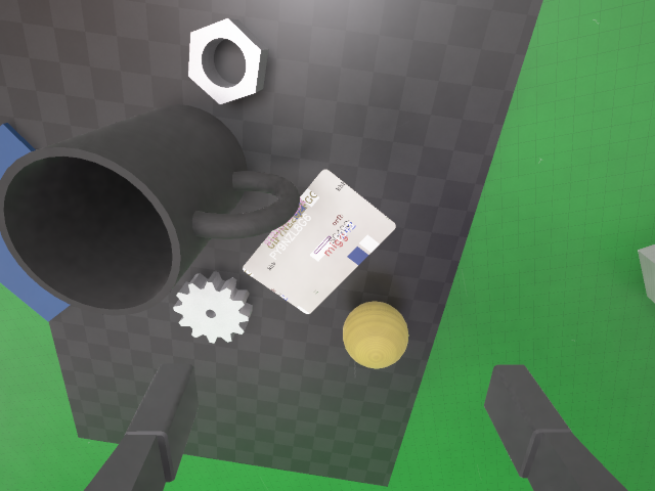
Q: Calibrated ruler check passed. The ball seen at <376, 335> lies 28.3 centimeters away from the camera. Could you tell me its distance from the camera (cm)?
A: 28.3
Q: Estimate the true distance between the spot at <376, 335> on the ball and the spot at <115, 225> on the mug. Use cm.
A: 18.6
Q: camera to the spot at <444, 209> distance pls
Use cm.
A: 28.3
